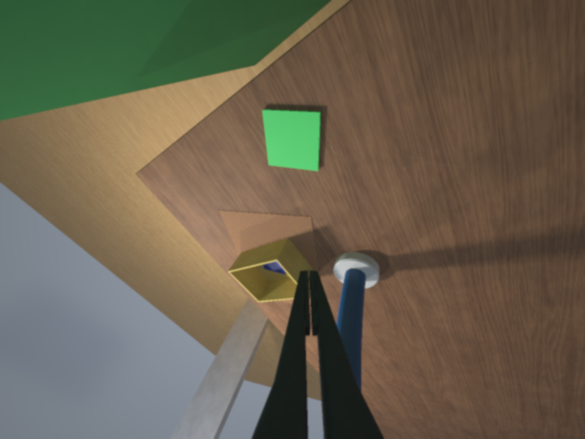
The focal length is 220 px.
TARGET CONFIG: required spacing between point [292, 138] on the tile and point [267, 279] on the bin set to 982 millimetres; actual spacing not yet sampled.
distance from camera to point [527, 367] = 472 millimetres
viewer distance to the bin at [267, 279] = 603 millimetres
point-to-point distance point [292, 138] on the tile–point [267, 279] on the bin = 400 millimetres
